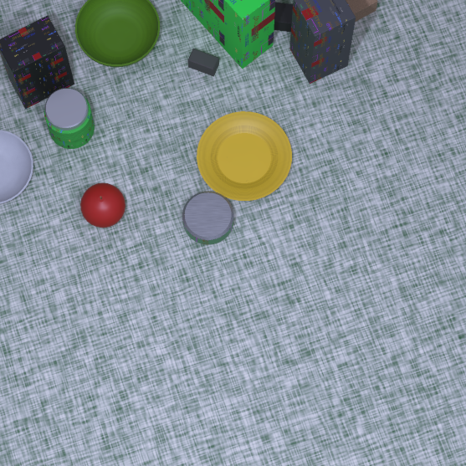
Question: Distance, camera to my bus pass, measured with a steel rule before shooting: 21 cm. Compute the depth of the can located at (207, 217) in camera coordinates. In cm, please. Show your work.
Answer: True size ≈ 8.3 cm
Endpoints: (183, 222), (233, 213)
Size in the image = √((233 - 183)² + (222 - 213)²) = 51 px
Focal length ≈ 1580 px
Depth = focal length · true size / size in the image = 1580 · 8.3 / 51 = 257.1 cm
